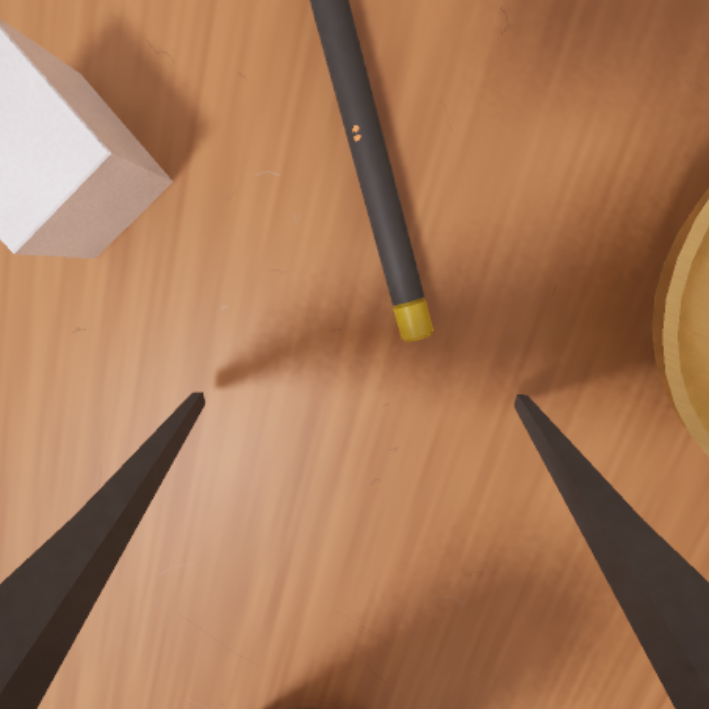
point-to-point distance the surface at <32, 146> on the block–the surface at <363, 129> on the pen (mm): 68
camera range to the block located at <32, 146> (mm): 71
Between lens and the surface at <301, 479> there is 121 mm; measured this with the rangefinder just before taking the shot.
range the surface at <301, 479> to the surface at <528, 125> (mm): 124
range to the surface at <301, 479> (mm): 121
